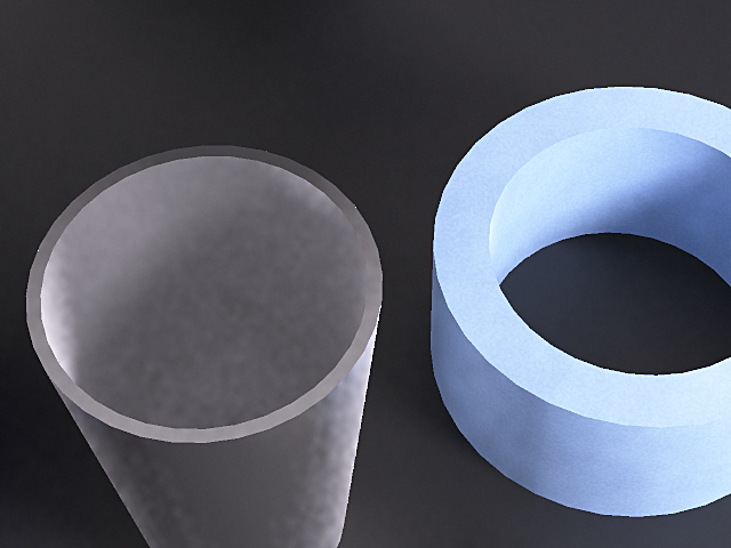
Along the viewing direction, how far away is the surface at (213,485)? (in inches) Roughly 13.1 inches.
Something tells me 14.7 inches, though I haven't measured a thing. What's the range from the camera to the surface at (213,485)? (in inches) Around 13.1 inches.
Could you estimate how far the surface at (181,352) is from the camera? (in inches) That's 15.7 inches.
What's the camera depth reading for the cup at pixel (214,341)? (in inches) About 15.8 inches.
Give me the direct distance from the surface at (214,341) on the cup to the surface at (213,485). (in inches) Estimated: 2.9 inches.
